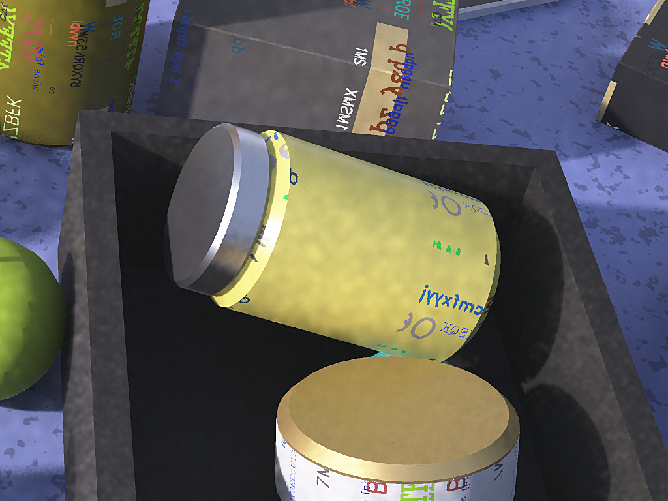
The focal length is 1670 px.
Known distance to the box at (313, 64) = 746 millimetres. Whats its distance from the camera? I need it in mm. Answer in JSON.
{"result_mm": 746}
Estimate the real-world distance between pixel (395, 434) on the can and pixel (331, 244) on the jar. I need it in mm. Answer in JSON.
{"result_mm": 75}
